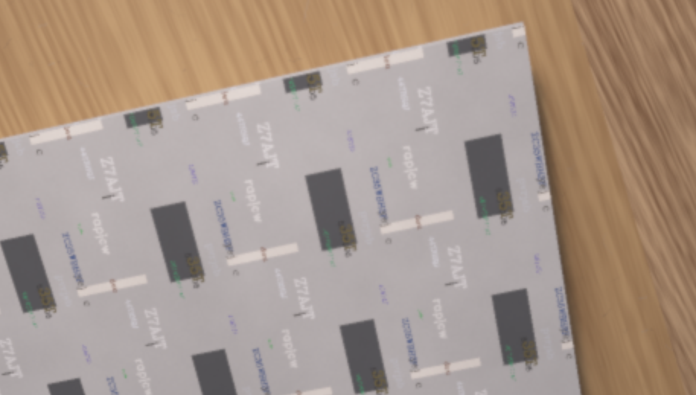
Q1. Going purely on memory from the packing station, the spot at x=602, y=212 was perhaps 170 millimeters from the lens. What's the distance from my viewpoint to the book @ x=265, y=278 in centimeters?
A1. 19.6cm

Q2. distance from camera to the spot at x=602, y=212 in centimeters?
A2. 21.3cm

